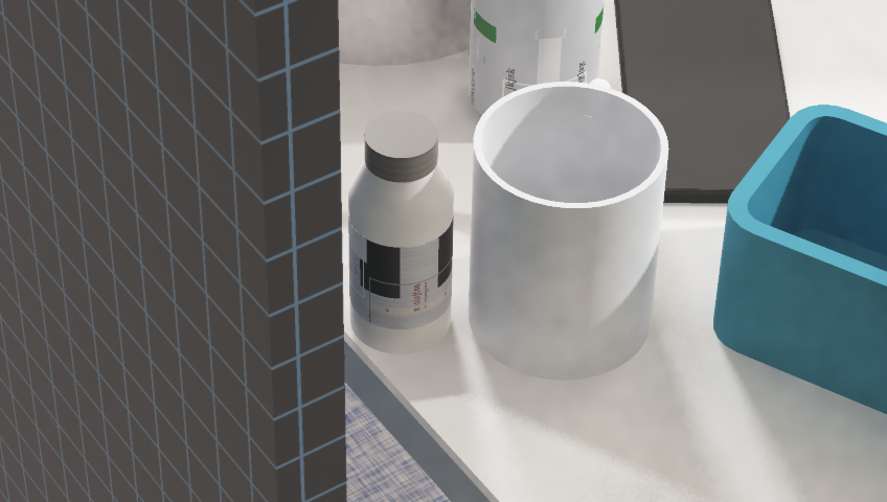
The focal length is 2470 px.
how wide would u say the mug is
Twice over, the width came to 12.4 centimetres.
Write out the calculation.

Physical span ≈ 12.4 cm, as given
There's nothing to calculate: the width is 12.4 cm.
